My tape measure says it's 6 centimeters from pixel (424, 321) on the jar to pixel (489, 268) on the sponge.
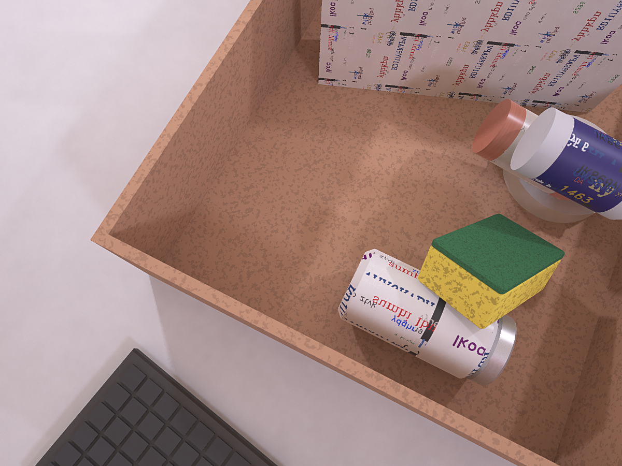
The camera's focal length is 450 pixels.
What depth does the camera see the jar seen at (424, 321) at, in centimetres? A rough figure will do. 32
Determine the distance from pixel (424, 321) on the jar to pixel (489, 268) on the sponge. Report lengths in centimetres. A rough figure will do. 6
